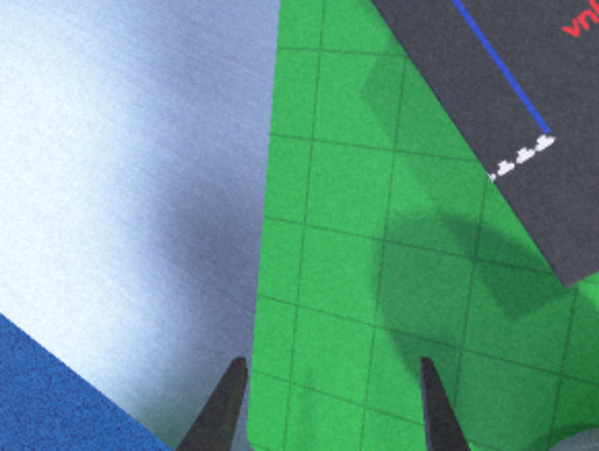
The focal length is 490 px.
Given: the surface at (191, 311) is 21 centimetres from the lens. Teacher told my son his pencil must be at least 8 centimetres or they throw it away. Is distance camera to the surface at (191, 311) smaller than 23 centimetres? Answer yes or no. Yes.
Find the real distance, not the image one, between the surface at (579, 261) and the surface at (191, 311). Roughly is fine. 16 centimetres.
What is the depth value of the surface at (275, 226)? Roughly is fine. 18 centimetres.
